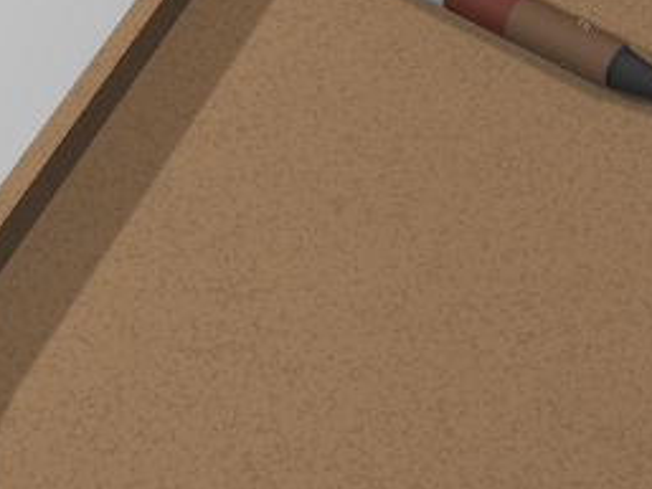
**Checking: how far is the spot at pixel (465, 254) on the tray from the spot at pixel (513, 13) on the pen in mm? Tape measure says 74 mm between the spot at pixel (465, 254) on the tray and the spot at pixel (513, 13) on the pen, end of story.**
74 millimetres.

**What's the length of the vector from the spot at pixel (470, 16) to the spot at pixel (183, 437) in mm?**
145 millimetres.

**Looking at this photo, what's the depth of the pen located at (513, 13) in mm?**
468 millimetres.

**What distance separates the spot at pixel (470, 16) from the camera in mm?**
477 millimetres.

